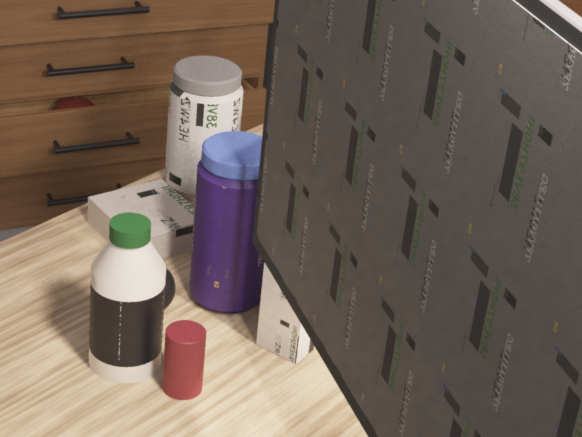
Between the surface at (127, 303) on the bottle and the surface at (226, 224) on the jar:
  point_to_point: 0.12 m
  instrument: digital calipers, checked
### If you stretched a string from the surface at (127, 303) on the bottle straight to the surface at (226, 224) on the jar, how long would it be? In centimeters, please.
12 cm.

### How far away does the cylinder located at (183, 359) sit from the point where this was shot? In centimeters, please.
95.1 cm.

